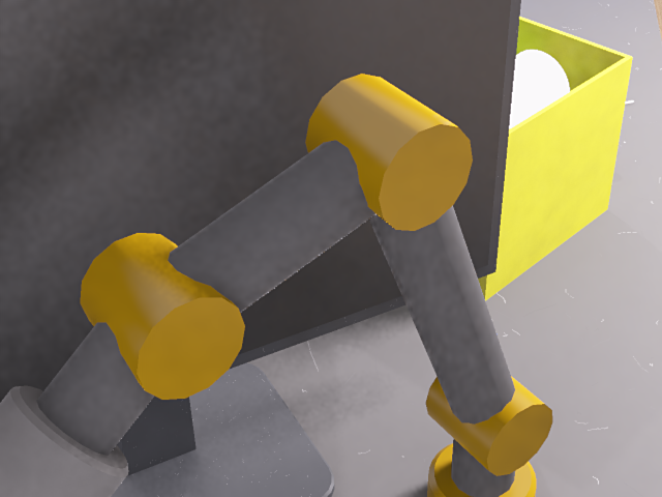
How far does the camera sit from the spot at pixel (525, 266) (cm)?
101.9 cm.
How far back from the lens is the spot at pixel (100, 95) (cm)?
62.5 cm.
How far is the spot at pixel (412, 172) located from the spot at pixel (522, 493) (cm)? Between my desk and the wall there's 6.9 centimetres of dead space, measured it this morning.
33 cm.
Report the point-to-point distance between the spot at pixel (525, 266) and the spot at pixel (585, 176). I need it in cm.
10.4 cm.
